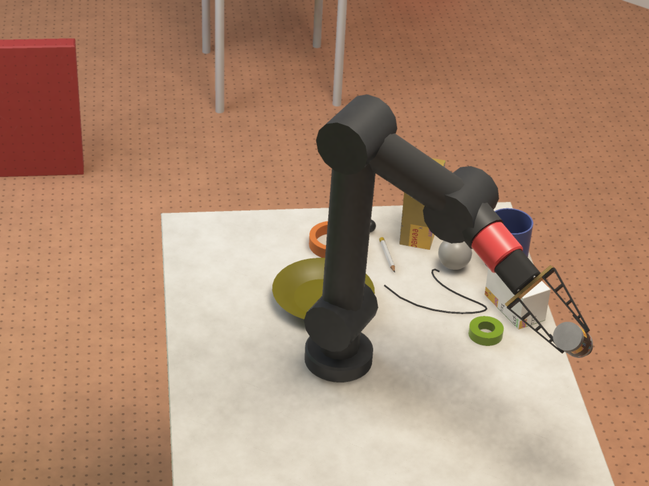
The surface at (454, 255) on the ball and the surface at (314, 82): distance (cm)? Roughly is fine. It's about 208 cm.
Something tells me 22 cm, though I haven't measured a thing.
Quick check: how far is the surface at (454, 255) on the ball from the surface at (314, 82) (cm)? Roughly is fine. They're about 208 cm apart.
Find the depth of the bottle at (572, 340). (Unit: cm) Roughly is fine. 232 cm from the camera.
